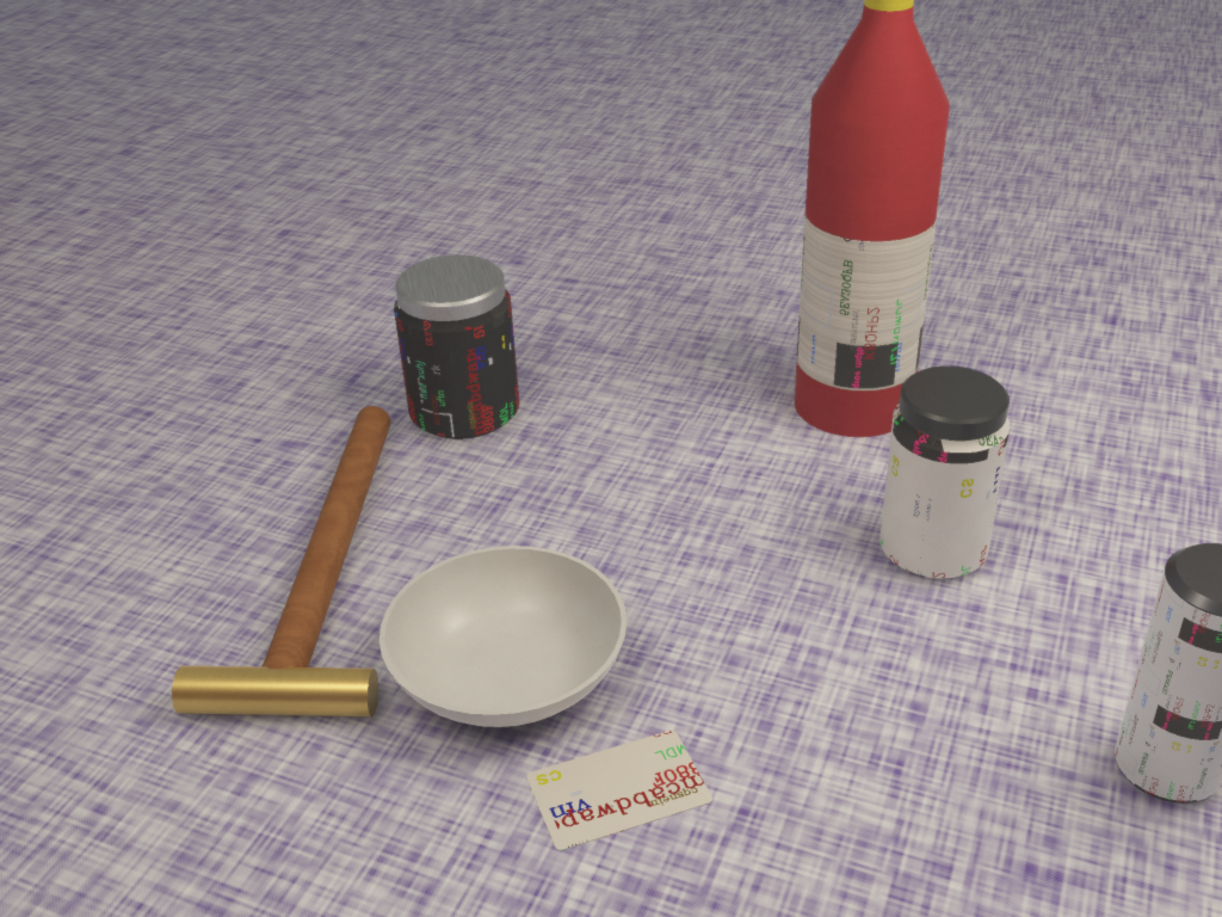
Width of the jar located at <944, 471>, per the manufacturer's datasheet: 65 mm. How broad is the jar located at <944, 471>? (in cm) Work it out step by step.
Real span = 6.5 cm (given)
There's nothing to calculate: the width is 6.5 cm.
